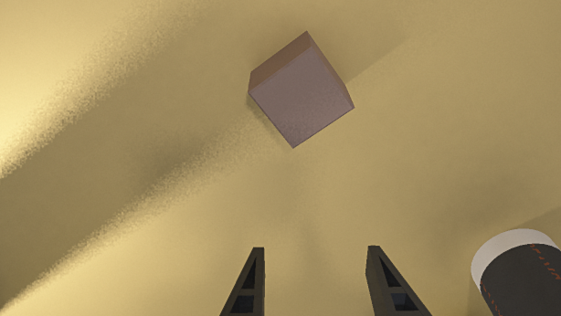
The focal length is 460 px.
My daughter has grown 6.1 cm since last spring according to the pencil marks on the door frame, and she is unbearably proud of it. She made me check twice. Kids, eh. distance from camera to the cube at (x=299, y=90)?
About 20.9 cm

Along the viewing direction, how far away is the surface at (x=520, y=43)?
About 23.6 cm

